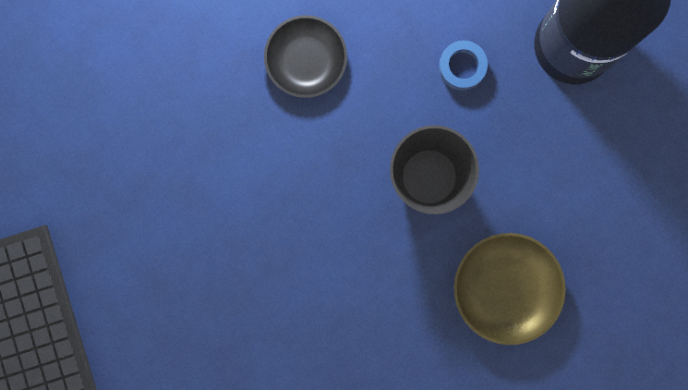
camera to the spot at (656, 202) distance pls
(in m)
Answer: 1.3 metres.
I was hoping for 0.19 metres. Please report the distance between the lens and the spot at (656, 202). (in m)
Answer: 1.3 metres.
